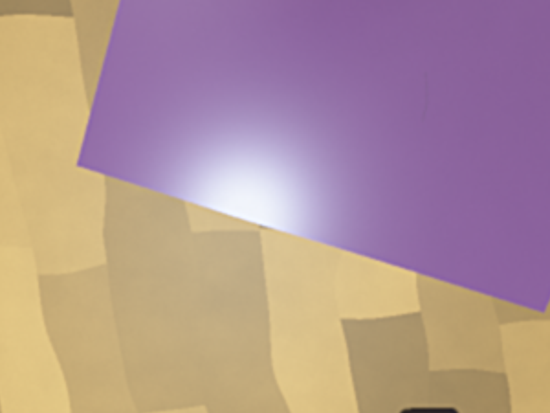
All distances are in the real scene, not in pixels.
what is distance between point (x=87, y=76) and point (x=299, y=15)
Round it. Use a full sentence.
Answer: The distance from point (x=87, y=76) to point (x=299, y=15) is 9 centimeters.
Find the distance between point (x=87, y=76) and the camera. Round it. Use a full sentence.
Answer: Along the camera's viewing axis, point (x=87, y=76) is 32 centimeters out.
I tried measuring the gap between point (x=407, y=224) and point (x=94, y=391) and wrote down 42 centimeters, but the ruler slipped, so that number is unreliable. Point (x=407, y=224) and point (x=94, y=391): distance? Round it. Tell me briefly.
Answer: Straight-line distance, point (x=407, y=224) to point (x=94, y=391): 16 centimeters.
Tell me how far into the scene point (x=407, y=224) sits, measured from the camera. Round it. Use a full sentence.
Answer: In camera coordinates, point (x=407, y=224) has a depth of 33 centimeters.
